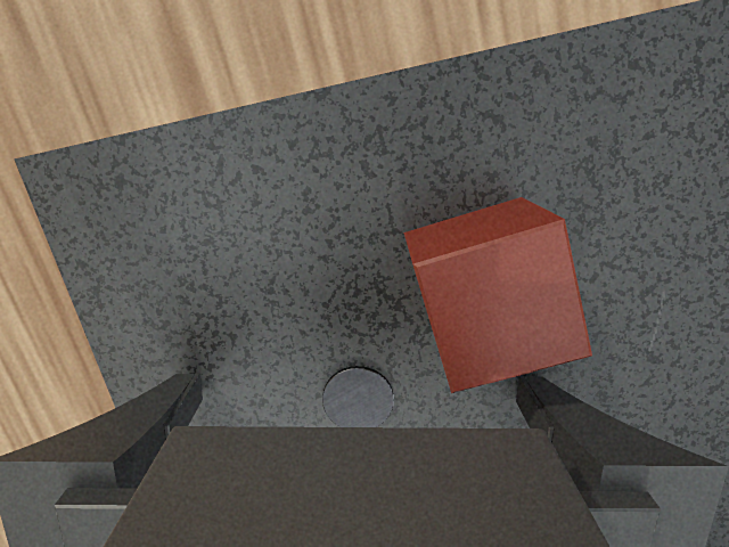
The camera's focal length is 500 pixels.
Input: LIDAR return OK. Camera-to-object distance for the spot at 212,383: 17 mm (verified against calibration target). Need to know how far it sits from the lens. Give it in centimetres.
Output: About 16.9 cm, going by the photo. Is 17 mm a typo?
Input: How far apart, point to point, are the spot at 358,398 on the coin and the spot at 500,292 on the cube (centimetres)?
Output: 7 cm.
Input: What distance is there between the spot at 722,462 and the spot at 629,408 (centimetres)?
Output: 4.2 cm.
